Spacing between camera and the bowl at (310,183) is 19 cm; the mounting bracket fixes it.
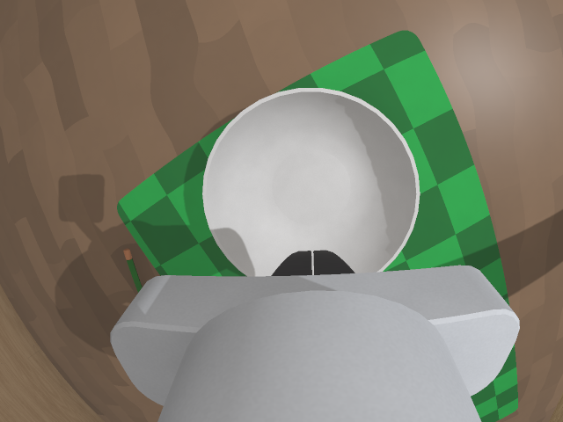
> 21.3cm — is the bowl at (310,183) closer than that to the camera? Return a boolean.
True
